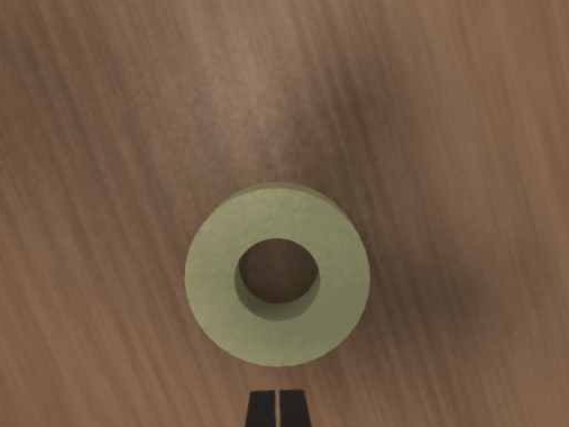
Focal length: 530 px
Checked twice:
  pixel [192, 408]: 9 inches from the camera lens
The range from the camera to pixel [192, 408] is 9 inches.
